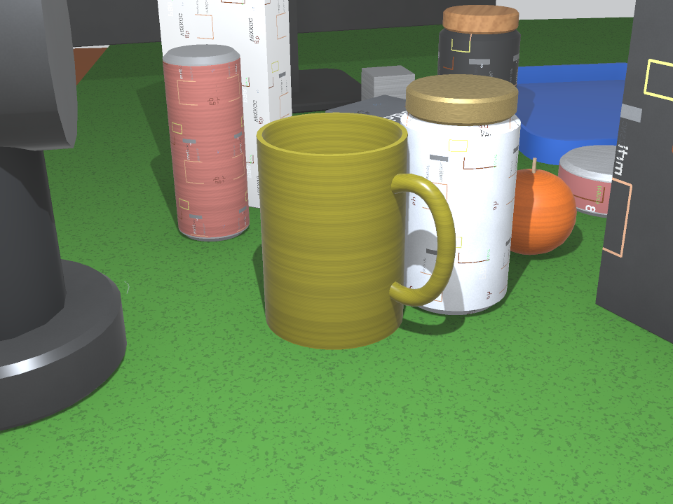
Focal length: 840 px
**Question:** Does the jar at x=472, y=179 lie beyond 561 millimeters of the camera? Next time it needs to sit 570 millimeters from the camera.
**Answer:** no

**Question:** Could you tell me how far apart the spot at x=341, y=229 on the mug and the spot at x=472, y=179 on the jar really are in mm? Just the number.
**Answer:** 81

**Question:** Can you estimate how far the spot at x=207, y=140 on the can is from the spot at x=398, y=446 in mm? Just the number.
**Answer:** 276

